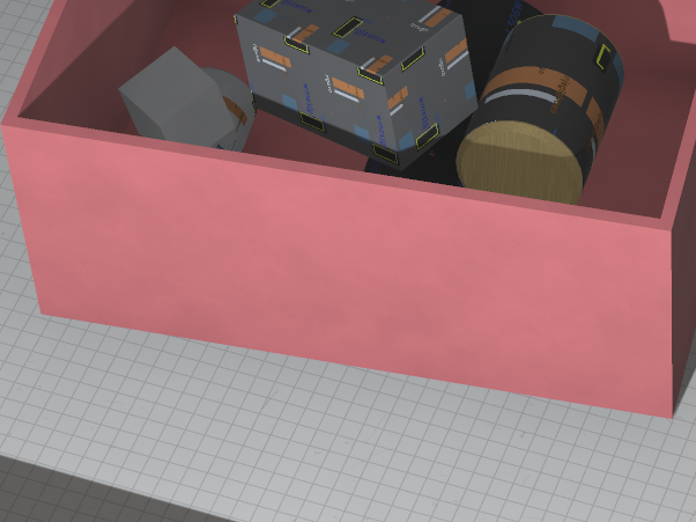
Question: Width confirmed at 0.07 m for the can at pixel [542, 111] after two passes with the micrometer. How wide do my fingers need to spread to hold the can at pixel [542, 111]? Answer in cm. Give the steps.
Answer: True size = 7.0 cm (from the question)
Answer: 7.0 cm
